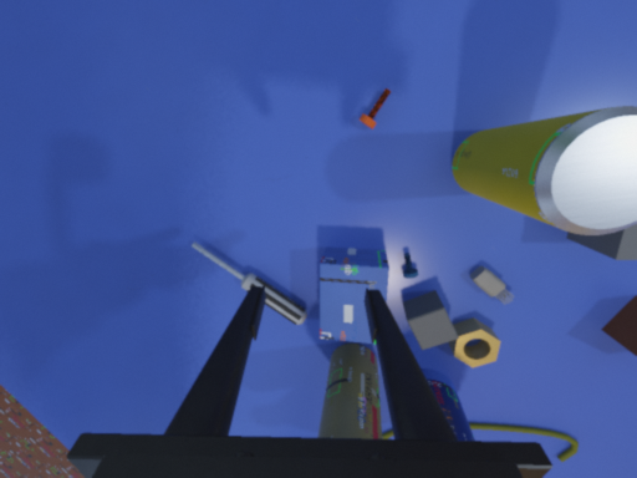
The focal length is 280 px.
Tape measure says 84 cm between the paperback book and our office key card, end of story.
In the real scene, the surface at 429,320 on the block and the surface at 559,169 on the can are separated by 17.1 cm, point to point.
